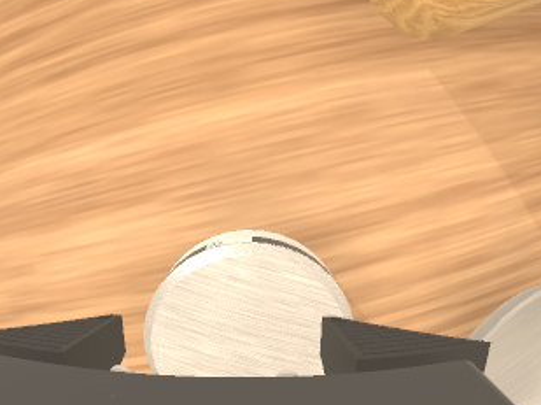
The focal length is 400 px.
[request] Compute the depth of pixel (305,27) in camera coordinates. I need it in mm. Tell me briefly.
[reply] Close to 167 mm.
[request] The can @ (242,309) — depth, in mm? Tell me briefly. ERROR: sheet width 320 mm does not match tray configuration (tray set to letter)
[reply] Somewhere near 143 mm.
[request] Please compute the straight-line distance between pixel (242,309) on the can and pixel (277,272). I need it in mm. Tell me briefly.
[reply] 19 mm or so.
